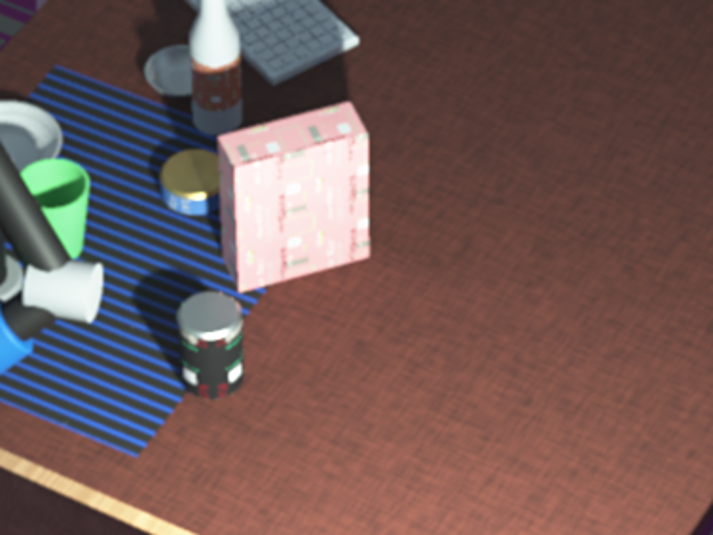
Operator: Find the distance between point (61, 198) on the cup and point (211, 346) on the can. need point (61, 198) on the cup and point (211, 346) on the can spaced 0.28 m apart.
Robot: Roughly 0.35 m in a straight line.
